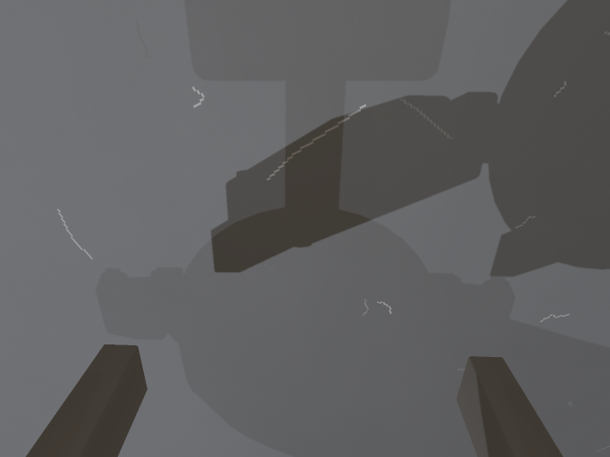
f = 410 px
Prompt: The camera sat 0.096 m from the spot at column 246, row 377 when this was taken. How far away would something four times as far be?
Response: 0.384 m

